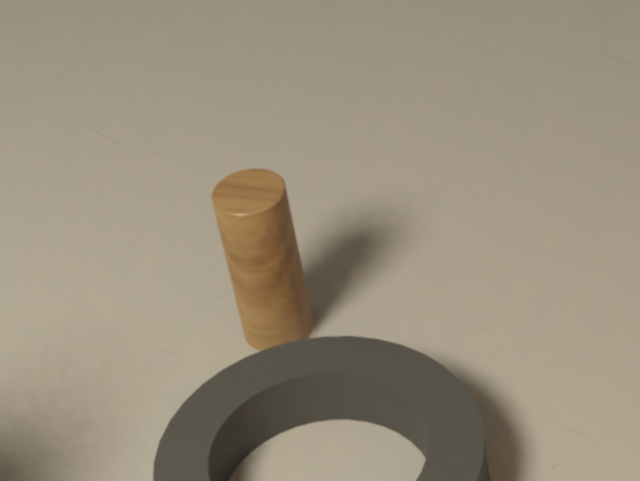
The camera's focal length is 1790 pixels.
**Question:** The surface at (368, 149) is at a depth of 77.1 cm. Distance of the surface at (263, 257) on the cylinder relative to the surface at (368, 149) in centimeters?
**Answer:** ~13.6 cm

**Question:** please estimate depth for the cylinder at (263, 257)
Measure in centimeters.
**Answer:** ~65 cm

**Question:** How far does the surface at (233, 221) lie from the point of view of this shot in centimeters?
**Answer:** ~64.1 cm

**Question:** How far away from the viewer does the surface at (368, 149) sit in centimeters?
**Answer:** 77.1 cm

